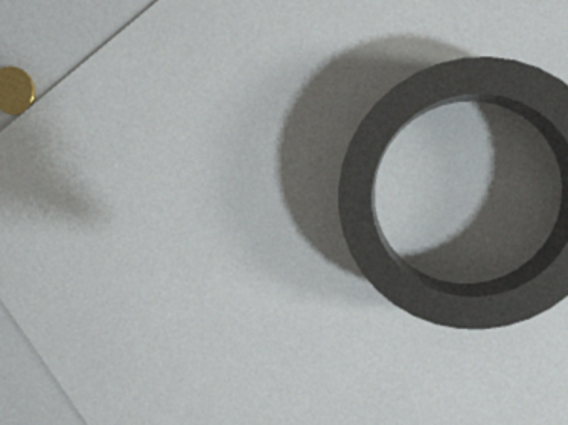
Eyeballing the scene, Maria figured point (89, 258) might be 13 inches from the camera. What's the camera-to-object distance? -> Point (89, 258) sits about 10.2 inches away.
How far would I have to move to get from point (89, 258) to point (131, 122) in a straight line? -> They're about 2.7 inches apart.
